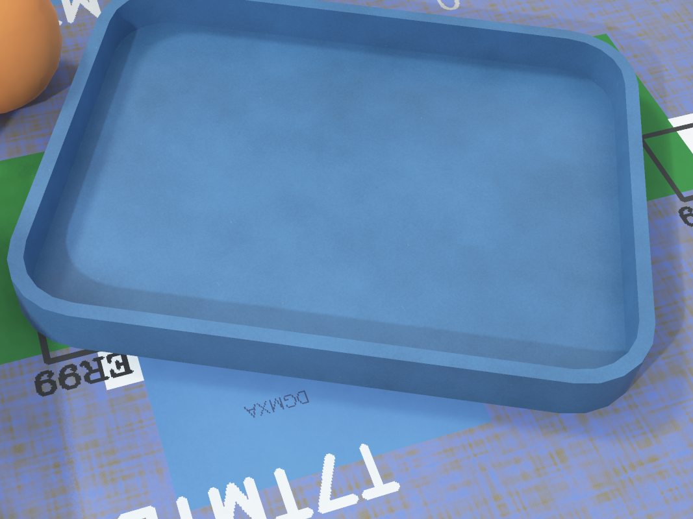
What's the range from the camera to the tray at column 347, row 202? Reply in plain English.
40 cm or so.

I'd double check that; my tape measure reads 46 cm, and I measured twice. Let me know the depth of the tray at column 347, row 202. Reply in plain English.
The camera is 46 cm from the tray at column 347, row 202.

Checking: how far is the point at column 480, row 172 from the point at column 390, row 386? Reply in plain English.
Straight line: 12 cm.

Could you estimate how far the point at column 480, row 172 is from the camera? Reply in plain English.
That's 47 cm.

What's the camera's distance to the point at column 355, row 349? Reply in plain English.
That's 39 cm.

